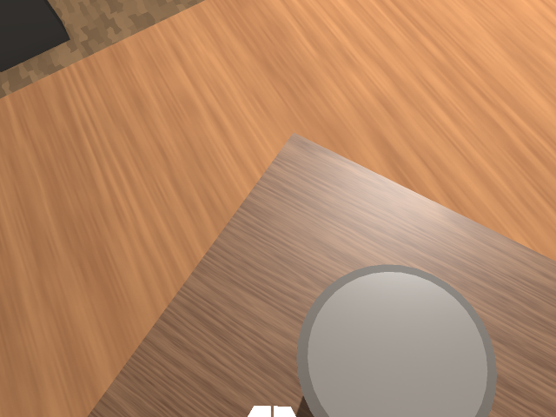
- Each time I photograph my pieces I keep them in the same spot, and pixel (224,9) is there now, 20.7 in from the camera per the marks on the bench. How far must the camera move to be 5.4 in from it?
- 15.3 in.
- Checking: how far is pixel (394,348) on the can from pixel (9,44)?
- Around 86.5 in.
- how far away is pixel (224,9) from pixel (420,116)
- Around 9.8 in.
